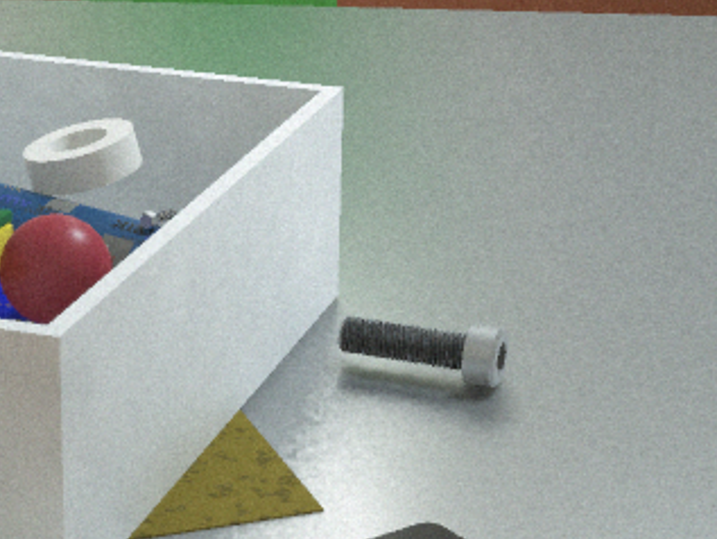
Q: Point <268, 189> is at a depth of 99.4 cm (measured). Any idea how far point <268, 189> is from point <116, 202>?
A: about 16.9 cm
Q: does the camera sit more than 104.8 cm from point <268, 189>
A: no
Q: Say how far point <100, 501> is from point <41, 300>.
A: about 10.3 cm
